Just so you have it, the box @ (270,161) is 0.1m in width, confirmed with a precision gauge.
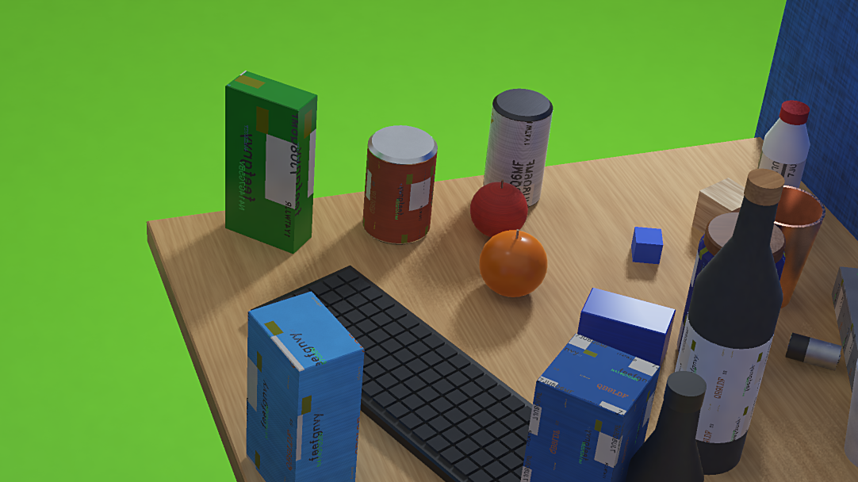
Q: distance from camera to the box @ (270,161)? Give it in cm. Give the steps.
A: Physical size: about 10.0 cm (from the question)
Endpoints: (225, 160), (314, 164)
Size in the image = sqrt((314 - 225)^2 + (164 - 160)^2) = 89 px
Focal length: about 1640 px
Depth = focal length * physical size / size in the image = 1640 * 10.0 / 89 = 184.3 cm
